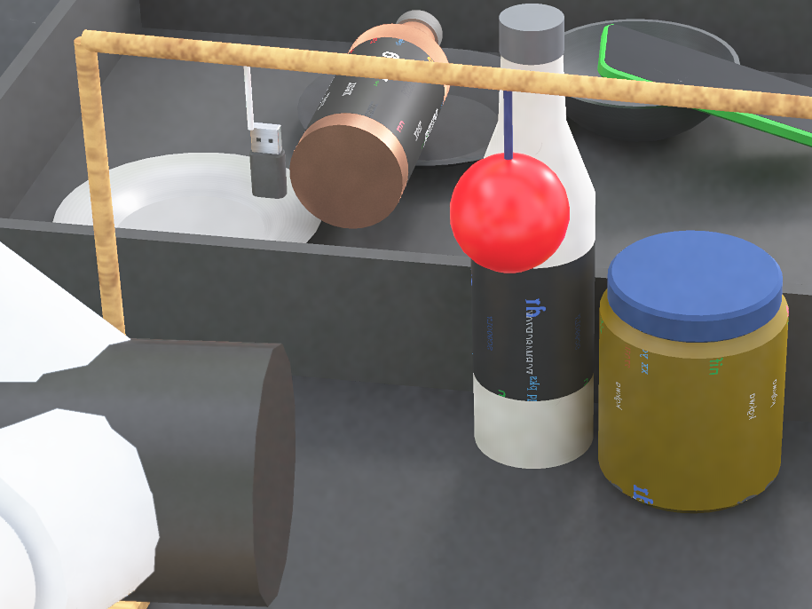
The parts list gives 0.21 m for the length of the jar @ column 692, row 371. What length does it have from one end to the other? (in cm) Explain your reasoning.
Actual span = 21.0 cm (as stated)
So the length is 21.0 cm.
